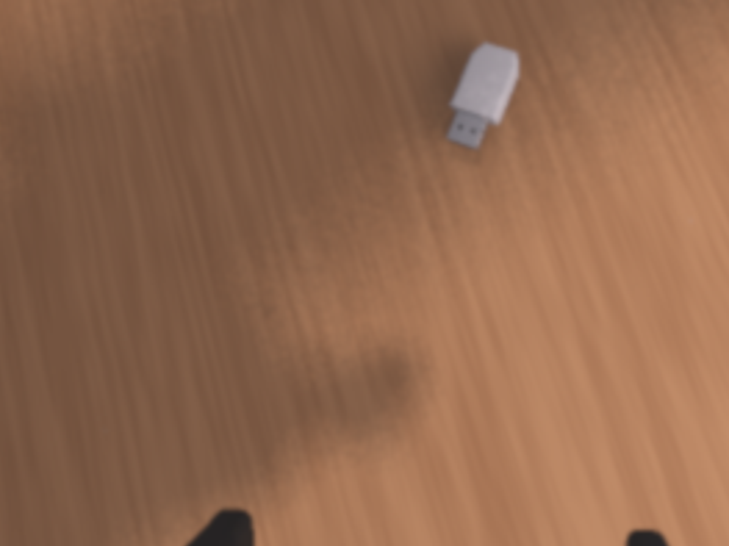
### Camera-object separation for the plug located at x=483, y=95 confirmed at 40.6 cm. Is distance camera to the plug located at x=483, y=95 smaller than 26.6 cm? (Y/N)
N

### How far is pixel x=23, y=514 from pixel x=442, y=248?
24.9 cm

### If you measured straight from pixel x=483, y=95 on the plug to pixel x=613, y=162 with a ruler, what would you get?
7.2 cm

